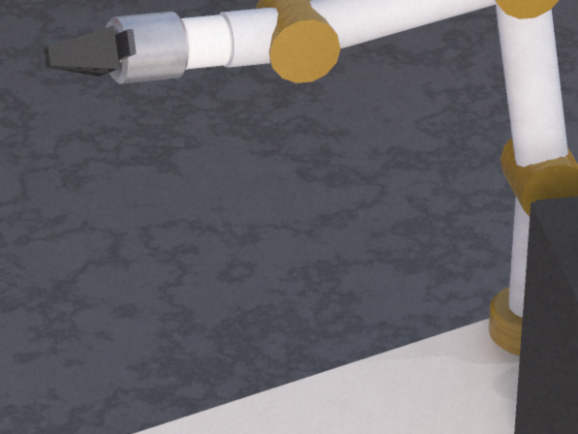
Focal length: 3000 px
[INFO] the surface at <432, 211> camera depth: 4.36 m
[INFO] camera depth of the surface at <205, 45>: 2.68 m
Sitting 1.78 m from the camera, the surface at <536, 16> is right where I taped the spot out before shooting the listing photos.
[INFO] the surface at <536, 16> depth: 1.78 m
